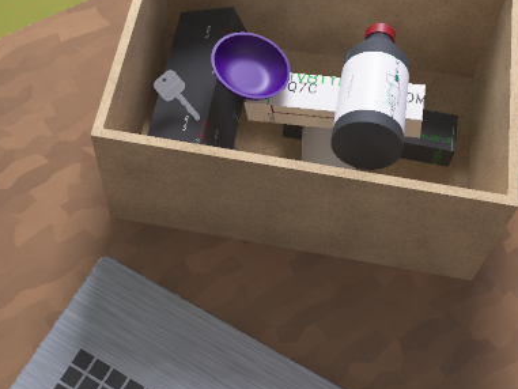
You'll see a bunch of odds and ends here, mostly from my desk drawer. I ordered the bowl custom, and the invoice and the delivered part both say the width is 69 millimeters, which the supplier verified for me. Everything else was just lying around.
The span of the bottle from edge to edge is 51 millimeters.
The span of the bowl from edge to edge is 69 millimeters.
